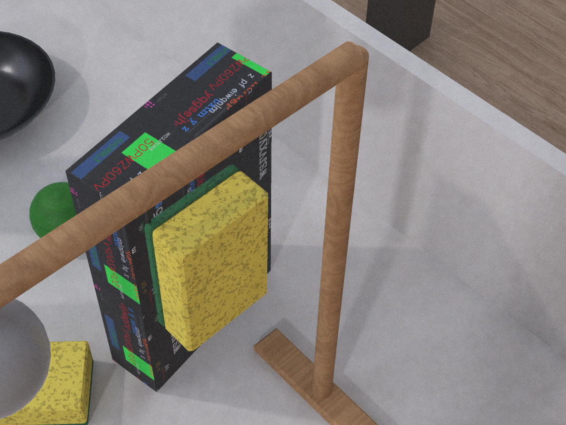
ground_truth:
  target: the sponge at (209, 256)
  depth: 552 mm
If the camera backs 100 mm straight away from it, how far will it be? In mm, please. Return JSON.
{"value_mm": 652}

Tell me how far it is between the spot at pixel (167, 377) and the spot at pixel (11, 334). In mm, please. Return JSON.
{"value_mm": 459}

